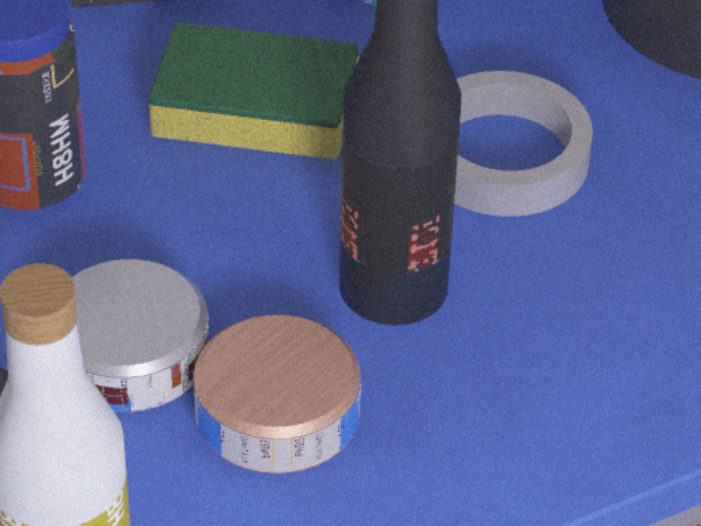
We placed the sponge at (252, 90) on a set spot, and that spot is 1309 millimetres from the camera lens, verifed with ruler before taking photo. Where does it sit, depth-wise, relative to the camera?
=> 1309 millimetres.
